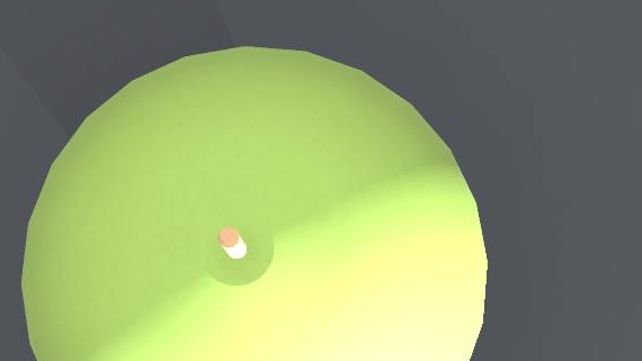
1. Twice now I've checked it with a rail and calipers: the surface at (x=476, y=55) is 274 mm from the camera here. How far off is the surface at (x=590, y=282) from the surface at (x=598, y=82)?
31 mm.
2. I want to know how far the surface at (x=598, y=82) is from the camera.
272 mm.
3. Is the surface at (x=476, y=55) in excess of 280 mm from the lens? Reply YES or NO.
NO.
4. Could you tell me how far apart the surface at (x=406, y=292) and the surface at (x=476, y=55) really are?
67 mm.
